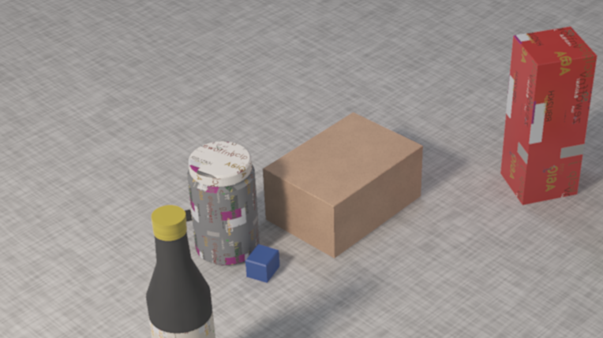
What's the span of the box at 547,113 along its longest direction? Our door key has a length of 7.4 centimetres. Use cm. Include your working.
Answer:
Distance from the camera ~ 144.3 cm
Edges: (540, 201), (556, 28)
Size in the image = sqrt((556 - 540)**2 + (201 - 28)**2) = 174 px
Focal length ~ 1220 px
Actual size = distance from the camera * size in the image / focal length = 144.3 * 174 / 1220 = 20.6 cm
